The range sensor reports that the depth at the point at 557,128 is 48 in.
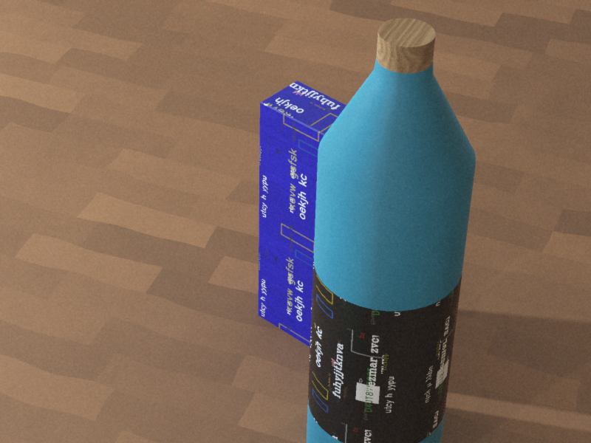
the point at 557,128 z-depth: 48 in
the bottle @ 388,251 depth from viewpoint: 30 in
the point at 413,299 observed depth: 31 in
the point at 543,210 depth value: 44 in
